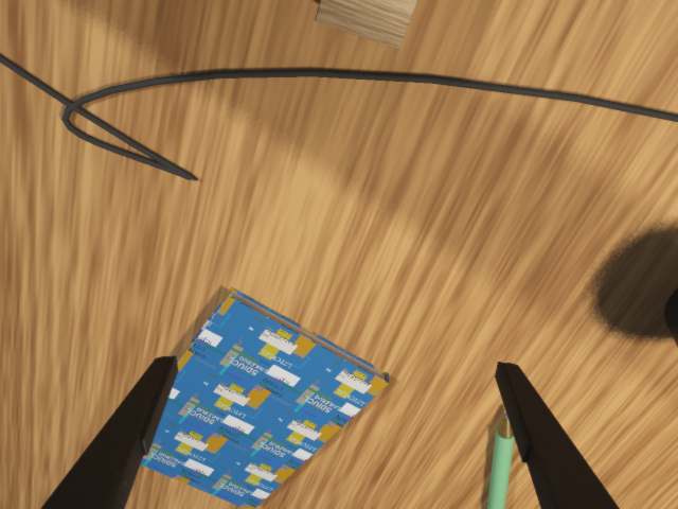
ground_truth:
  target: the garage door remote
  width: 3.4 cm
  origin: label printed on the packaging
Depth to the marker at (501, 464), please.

46.3 cm

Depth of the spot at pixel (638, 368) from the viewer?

42.3 cm

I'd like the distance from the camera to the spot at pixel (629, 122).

32.3 cm

